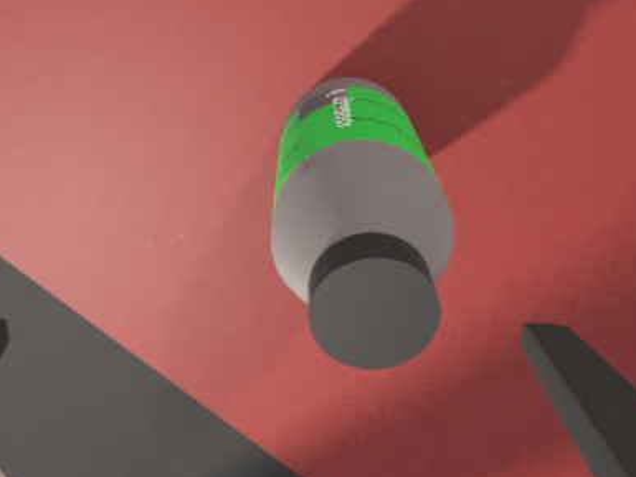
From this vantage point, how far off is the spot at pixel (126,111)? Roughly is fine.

Close to 0.26 m.

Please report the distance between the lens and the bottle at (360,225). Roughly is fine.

Its depth is about 0.16 m.

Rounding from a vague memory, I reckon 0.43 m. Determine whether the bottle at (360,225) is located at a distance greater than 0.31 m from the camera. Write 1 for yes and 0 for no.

0

